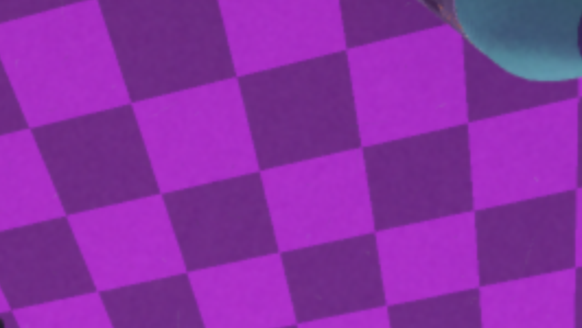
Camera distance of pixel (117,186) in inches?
12.6 inches

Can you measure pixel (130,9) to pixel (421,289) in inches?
8.5 inches

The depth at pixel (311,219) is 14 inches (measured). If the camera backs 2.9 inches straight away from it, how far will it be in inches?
16.9 inches

